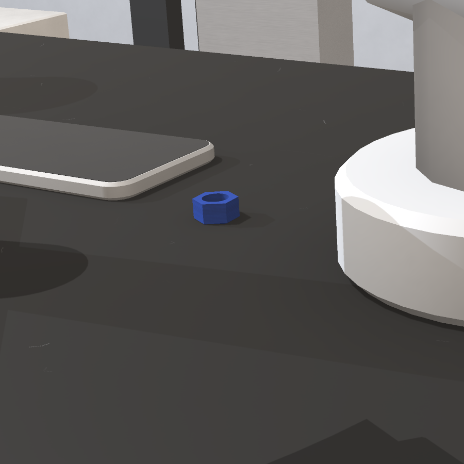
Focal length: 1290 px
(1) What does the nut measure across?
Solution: 1.8 centimeters
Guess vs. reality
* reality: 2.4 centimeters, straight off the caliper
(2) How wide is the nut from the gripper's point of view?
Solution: 2.4 centimeters
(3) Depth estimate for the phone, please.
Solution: 78.8 centimeters
